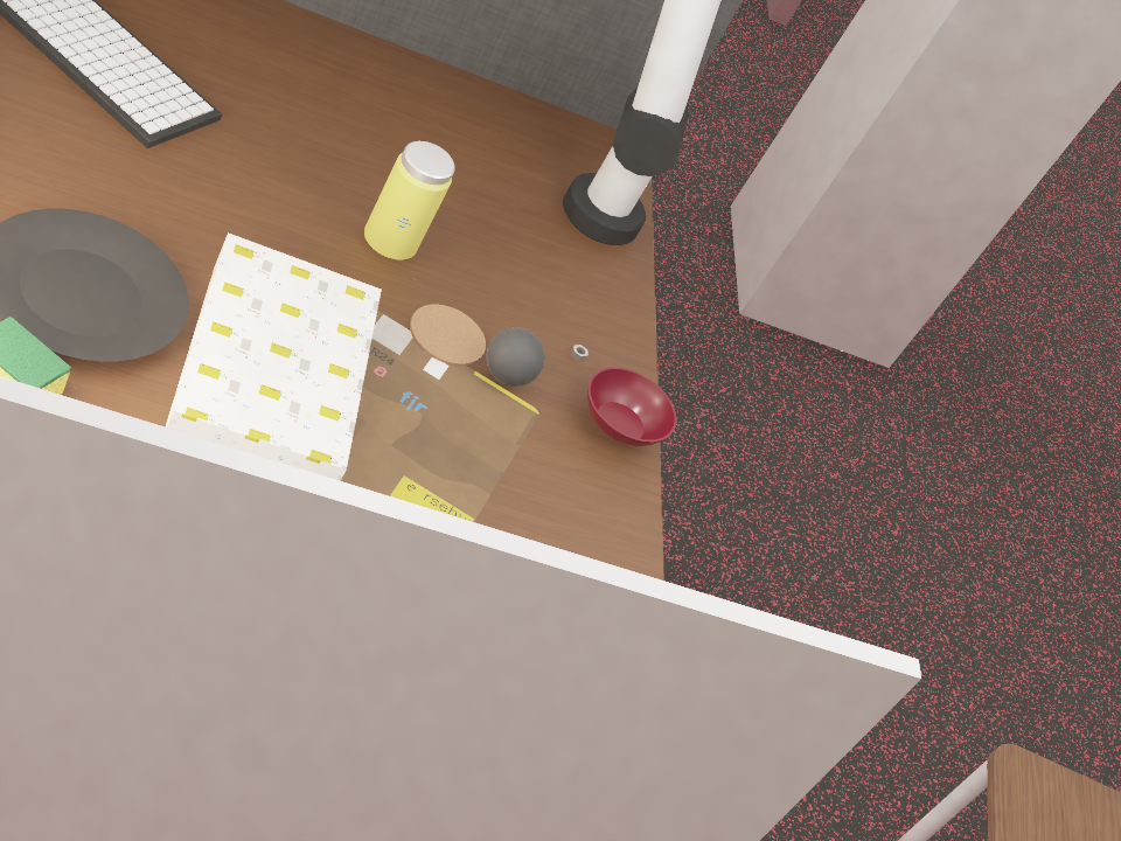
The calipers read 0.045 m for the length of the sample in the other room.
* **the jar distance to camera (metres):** 2.11
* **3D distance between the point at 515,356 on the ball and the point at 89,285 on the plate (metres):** 0.5
